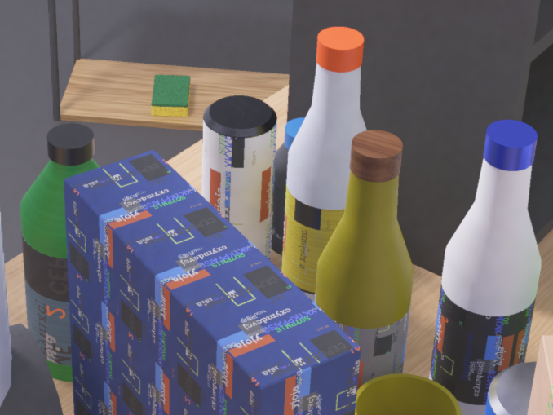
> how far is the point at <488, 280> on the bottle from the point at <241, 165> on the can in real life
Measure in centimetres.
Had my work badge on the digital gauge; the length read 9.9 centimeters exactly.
23
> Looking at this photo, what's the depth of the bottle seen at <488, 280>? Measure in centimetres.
97.1
